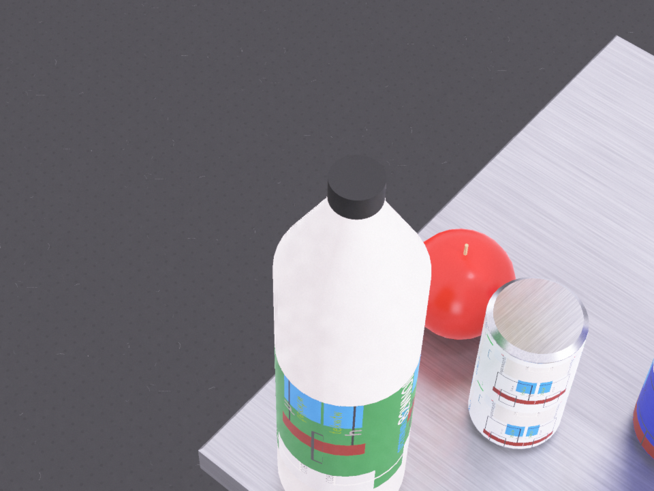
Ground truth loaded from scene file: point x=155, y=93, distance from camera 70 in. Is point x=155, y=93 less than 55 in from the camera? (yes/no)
no
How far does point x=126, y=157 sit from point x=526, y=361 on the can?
The direct distance between point x=526, y=361 on the can and point x=126, y=157 works out to 44 in.
